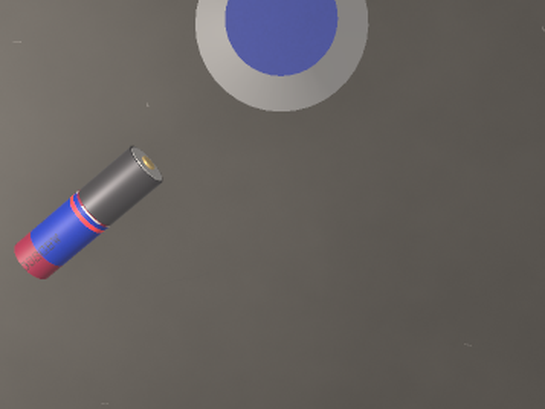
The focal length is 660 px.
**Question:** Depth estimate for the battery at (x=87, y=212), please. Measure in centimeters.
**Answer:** 28.3cm from the camera.

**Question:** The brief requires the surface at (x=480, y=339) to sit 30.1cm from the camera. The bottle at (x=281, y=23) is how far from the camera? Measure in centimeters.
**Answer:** 17.4cm.

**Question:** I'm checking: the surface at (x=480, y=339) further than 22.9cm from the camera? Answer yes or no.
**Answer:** yes

